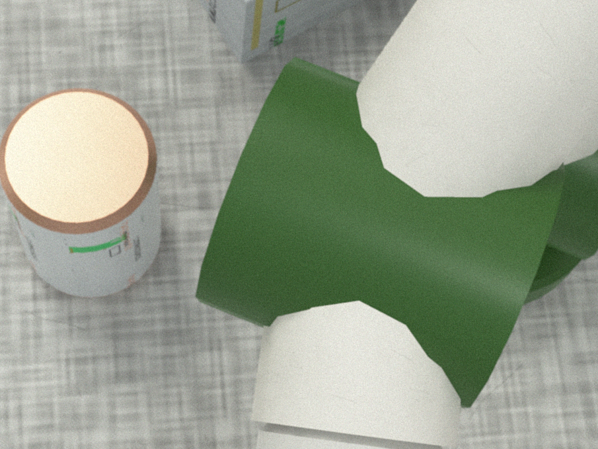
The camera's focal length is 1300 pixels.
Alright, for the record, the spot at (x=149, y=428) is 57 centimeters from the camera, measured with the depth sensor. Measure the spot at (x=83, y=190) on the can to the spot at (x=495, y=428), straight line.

21 centimeters

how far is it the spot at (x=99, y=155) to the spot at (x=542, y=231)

22 centimeters

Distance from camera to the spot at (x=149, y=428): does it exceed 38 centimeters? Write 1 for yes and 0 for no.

1

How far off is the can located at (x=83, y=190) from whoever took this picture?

51 centimeters

